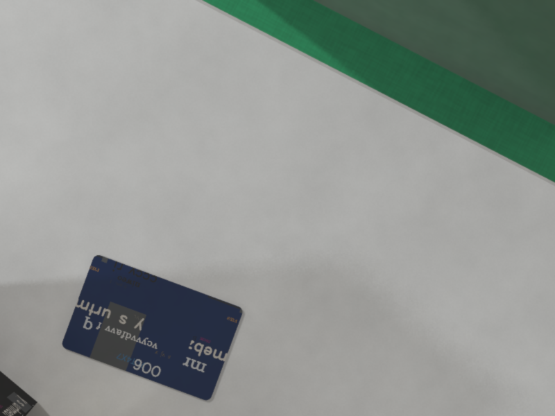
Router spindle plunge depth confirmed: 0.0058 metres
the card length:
0.085 metres
